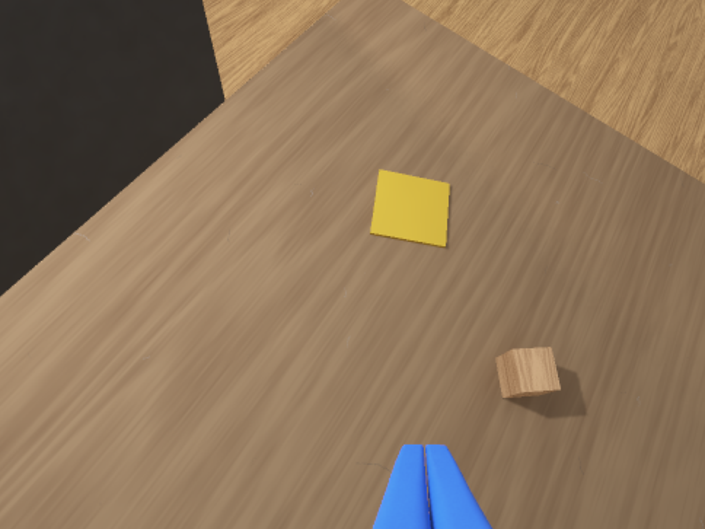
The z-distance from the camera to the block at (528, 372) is 315 mm.
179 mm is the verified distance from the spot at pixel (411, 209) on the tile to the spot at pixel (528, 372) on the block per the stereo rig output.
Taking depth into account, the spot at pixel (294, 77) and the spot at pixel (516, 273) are 298 mm apart.
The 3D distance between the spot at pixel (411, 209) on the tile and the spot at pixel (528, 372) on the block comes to 179 mm.
